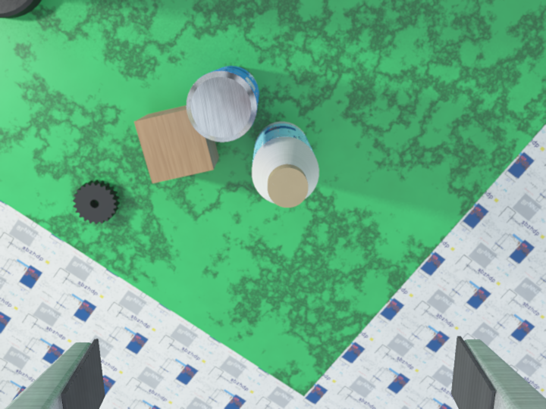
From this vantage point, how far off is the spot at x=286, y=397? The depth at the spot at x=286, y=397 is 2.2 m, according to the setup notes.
2.2 m
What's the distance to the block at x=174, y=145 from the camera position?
0.629 m
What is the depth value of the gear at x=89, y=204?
0.707 m
